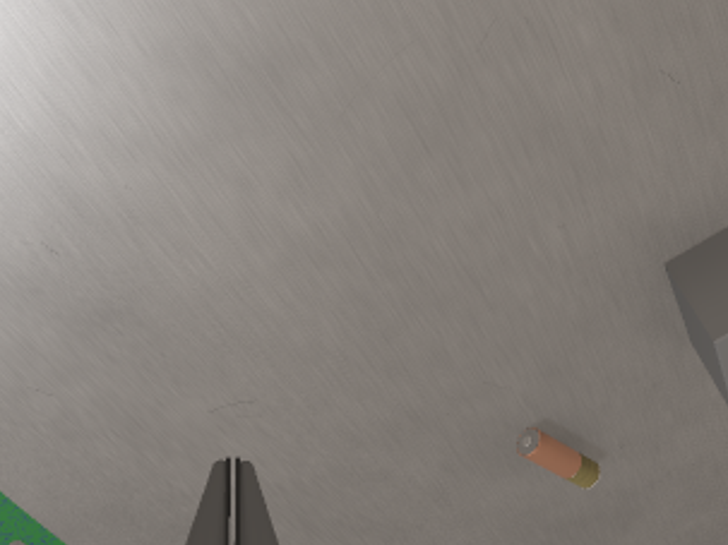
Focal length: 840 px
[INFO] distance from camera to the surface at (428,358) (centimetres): 34.6
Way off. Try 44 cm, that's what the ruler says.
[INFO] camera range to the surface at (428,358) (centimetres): 44
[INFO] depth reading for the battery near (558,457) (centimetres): 48.2
